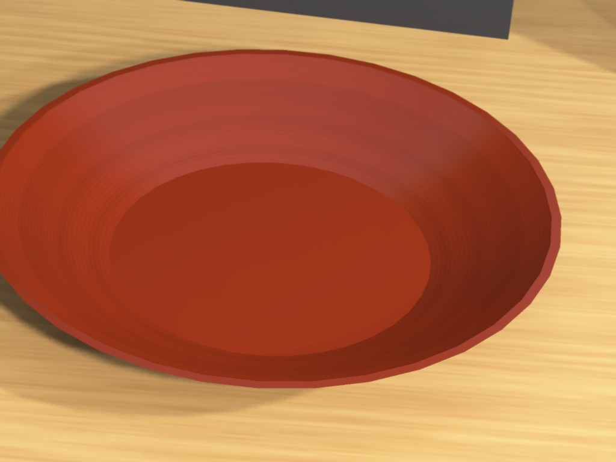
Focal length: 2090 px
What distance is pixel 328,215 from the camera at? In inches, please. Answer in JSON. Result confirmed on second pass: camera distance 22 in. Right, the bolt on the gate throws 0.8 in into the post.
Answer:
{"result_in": 22}
